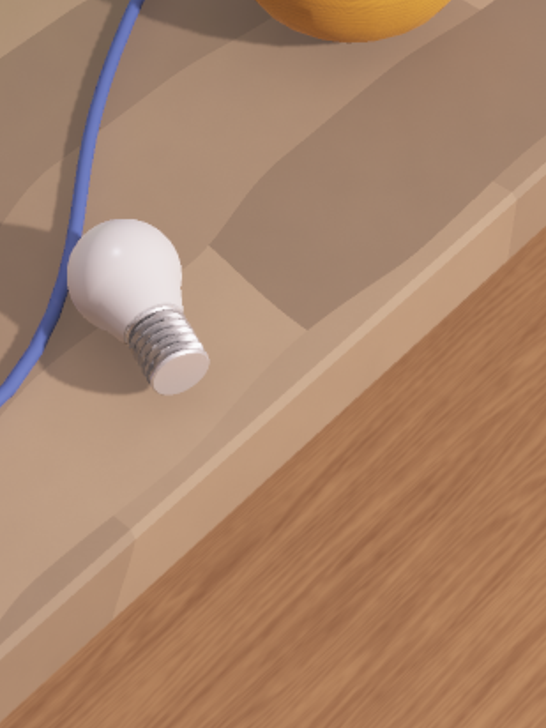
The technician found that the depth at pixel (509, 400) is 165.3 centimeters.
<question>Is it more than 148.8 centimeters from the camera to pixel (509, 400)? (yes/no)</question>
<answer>Yes</answer>
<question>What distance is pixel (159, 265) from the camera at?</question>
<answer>~61.5 centimeters</answer>
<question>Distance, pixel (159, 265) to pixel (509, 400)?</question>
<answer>~106.6 centimeters</answer>
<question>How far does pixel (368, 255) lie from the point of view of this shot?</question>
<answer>~65.7 centimeters</answer>
